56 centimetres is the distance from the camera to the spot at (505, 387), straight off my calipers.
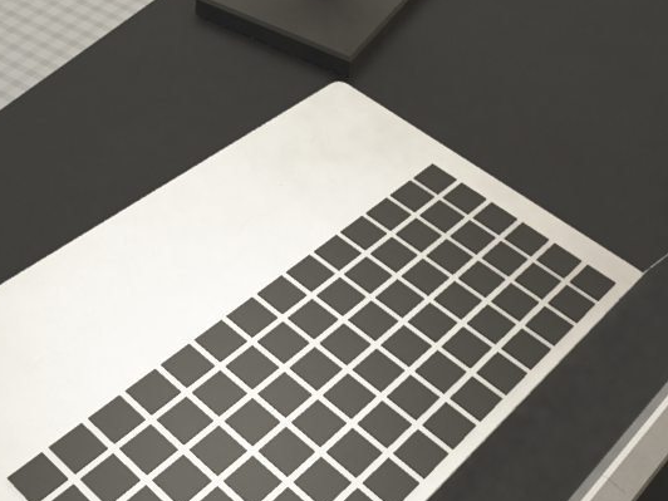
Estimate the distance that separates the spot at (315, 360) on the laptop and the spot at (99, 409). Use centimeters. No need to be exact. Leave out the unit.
12

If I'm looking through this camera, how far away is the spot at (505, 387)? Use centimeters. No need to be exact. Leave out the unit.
56

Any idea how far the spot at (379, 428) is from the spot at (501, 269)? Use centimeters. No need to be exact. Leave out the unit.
15

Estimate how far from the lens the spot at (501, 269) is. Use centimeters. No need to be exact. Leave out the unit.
62

